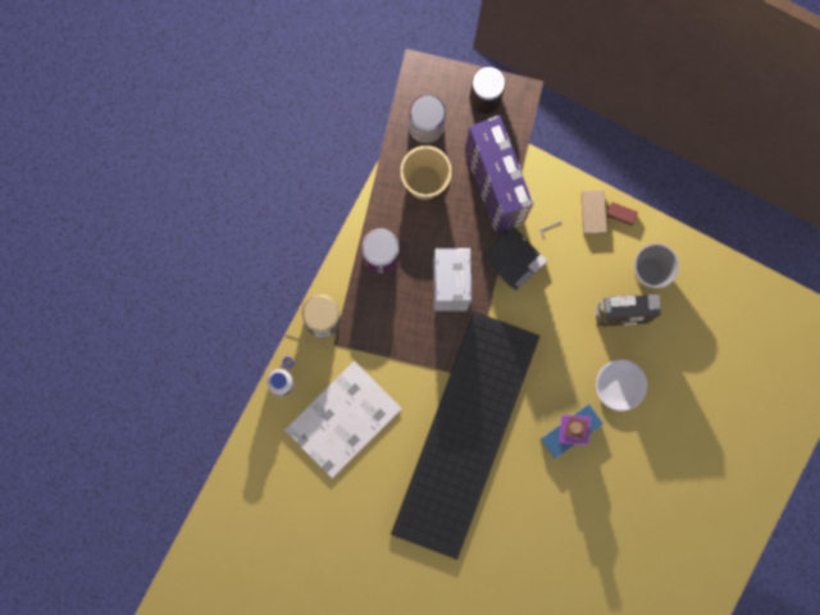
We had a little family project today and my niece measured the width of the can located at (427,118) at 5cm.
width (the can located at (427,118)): 5cm
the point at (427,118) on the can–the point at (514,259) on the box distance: 24cm
